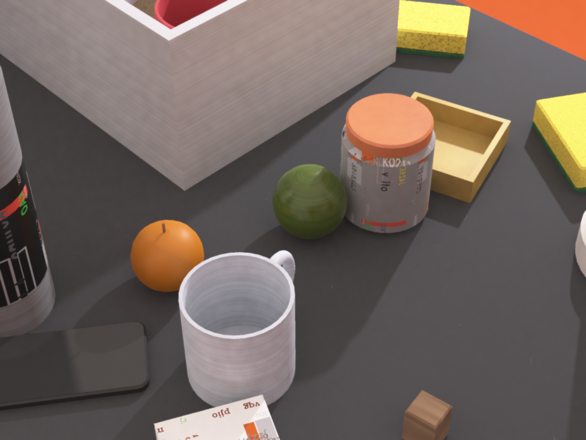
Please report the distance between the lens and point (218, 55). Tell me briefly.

Maybe 940 millimetres.

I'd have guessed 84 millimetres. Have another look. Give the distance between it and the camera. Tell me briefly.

940 millimetres from the camera.

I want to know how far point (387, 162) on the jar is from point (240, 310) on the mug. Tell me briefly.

I get 178 millimetres.

